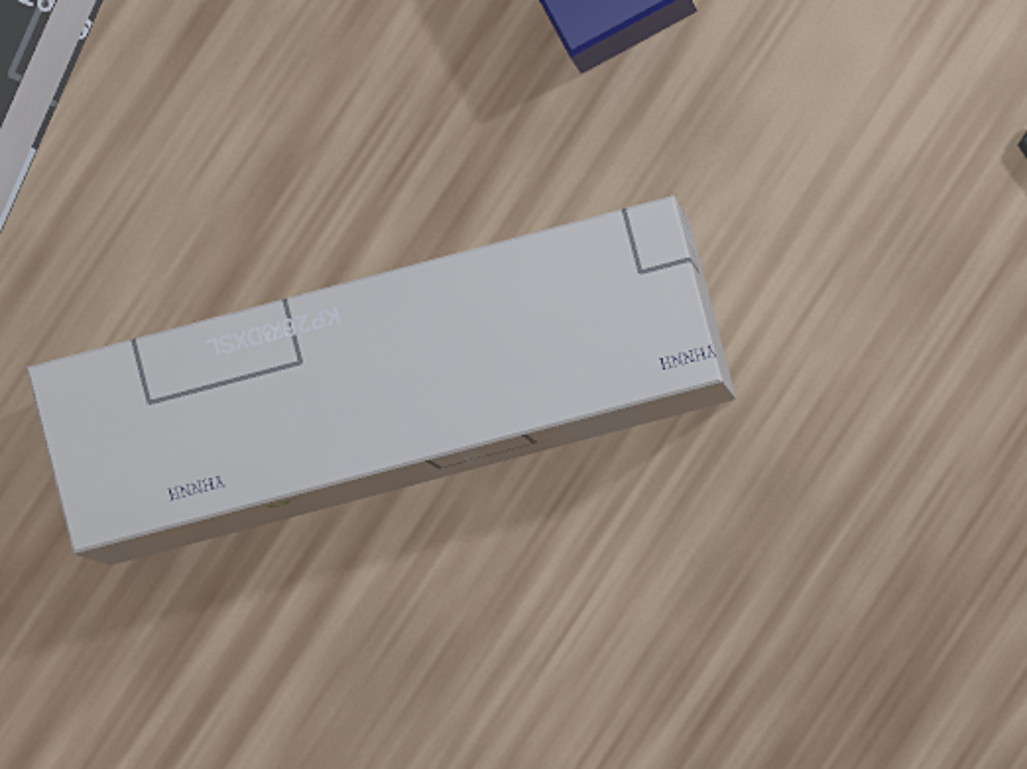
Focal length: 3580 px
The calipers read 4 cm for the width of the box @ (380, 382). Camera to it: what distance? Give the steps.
True span = 4.0 cm (your figure)
Endpoints: (353, 282), (407, 483)
Apparent span = sqrt((407 - 353)^2 + (483 - 282)^2) = 208 px
Depth = focal length * true span / apparent span = 3580 * 4.0 / 208 = 68.8 cm
